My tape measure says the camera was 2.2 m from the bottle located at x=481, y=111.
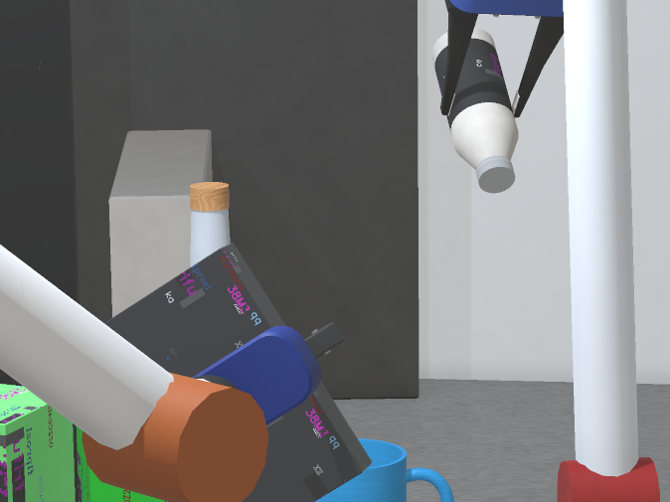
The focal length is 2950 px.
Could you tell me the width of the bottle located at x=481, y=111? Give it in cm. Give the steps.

Depth ≈ 220.0 cm (given)
Endpoints: (447, 120), (510, 103)
Apparent span = √((510 - 447)² + (120 - 103)²) = 65 px
Physical span = depth × apparent span / focal length = 220.0 × 65 / 2950 = 4.8 cm
